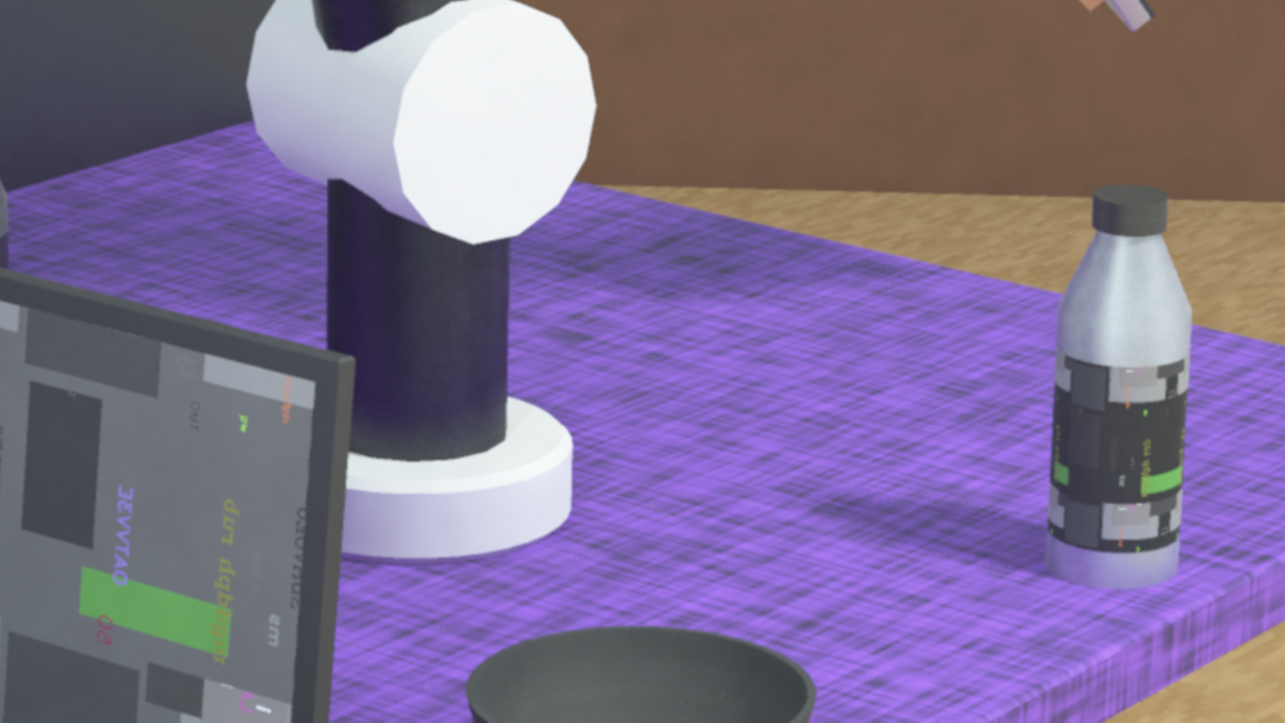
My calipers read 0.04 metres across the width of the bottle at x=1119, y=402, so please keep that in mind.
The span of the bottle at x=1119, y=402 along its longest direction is 0.12 metres.
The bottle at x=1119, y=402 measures 0.04 metres across.
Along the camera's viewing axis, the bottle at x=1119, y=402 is 1.45 metres out.
